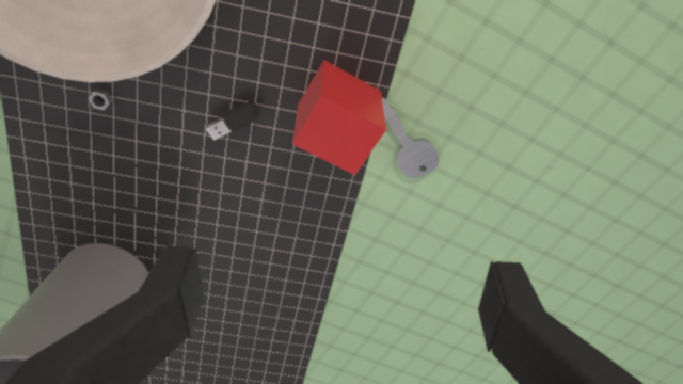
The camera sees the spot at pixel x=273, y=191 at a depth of 32.8 cm.
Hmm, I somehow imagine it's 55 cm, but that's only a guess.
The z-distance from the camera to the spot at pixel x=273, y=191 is 32.8 cm.
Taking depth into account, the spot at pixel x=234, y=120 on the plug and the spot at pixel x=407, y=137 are 9.6 cm apart.
